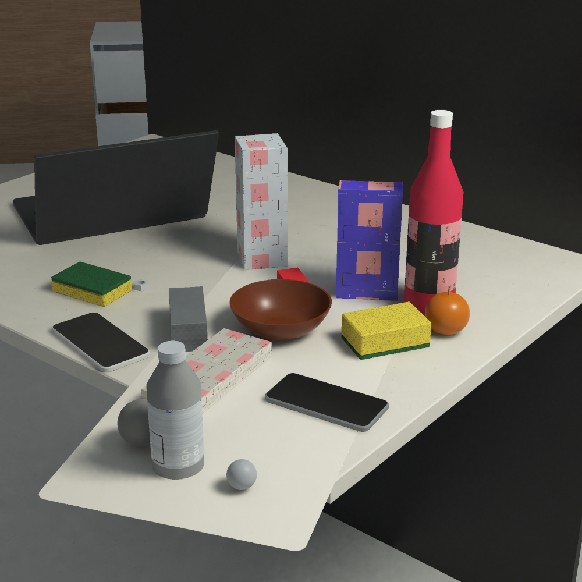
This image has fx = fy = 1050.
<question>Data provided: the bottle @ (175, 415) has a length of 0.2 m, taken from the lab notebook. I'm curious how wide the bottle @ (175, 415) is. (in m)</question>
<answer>~0.073 m</answer>
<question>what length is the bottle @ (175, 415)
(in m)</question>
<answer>0.2 m</answer>
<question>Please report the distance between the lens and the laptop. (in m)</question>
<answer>~2.166 m</answer>
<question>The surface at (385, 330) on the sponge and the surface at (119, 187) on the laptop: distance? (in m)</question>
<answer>~0.708 m</answer>
